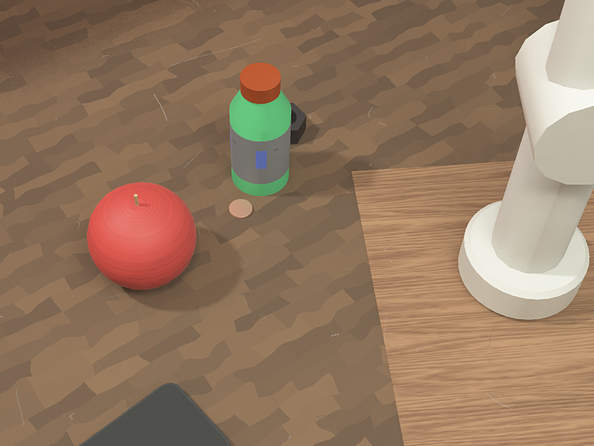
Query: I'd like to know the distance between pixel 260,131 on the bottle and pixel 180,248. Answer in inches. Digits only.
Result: 4.3
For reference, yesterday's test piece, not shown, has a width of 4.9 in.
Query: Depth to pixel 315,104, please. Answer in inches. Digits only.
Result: 32.7
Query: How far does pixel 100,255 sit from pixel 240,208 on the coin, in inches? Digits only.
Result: 5.3
